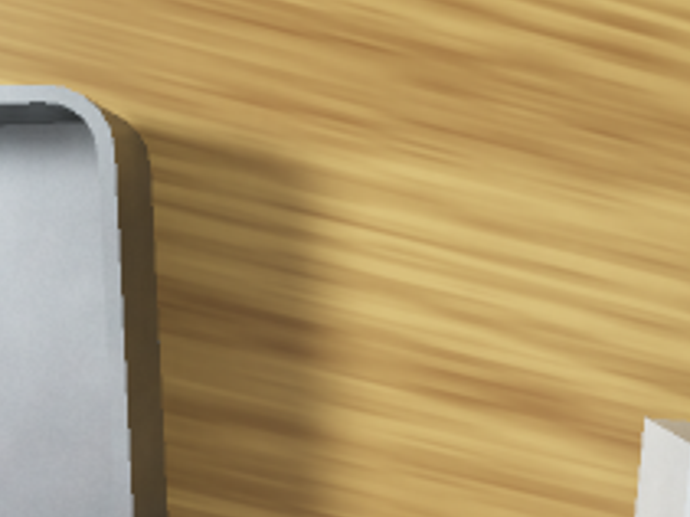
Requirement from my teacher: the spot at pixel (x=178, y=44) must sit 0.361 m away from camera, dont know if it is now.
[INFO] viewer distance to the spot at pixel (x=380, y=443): 0.274 m
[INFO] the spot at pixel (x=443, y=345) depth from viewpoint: 0.274 m
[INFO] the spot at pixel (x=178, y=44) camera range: 0.277 m
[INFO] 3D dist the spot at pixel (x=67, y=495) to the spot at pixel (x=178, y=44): 0.1 m
